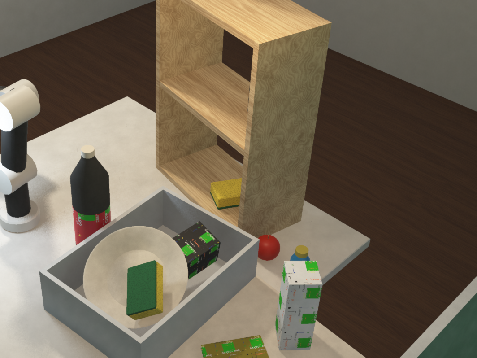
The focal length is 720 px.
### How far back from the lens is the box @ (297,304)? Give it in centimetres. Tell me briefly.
About 148 centimetres.

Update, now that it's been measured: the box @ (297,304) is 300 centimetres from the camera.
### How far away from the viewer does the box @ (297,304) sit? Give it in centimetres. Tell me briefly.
300 centimetres, going by the figure you gave.

